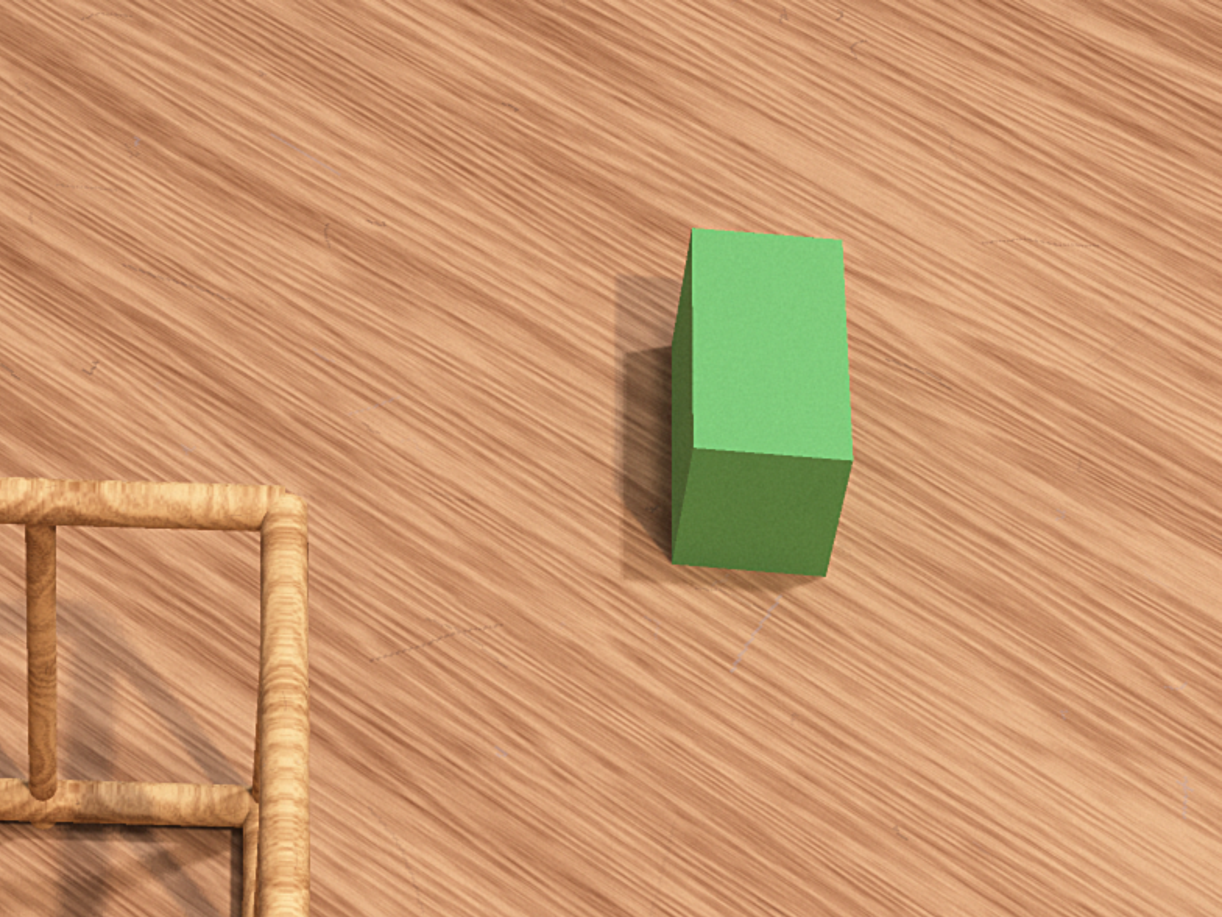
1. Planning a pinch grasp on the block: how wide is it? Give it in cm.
About 4.5 cm across.
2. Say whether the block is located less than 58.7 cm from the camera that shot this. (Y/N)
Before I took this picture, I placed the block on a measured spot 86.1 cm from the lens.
N
